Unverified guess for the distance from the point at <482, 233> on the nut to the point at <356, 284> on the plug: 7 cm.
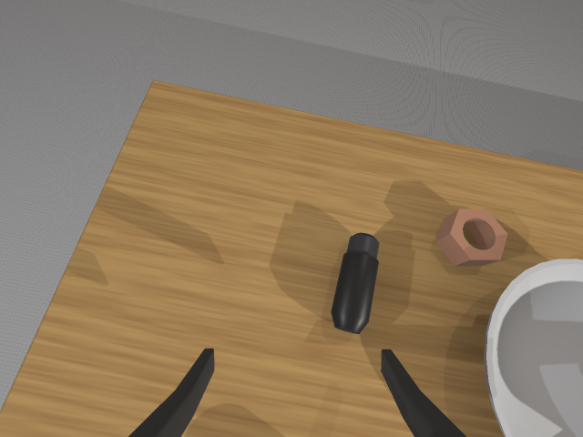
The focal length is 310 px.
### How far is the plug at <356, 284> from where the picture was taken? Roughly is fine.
17 cm

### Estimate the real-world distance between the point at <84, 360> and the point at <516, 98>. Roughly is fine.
174 cm

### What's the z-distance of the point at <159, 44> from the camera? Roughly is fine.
129 cm

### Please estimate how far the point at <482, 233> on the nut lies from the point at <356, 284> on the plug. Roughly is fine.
10 cm

